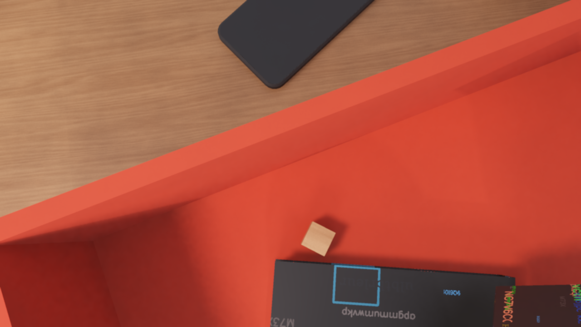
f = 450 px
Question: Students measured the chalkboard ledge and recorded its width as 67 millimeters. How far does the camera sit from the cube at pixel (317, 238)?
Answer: The depth of the cube at pixel (317, 238) is 312 millimeters.

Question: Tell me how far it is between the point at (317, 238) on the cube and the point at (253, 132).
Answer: A string stretched from the point at (317, 238) on the cube to the point at (253, 132) would measure 119 millimeters.

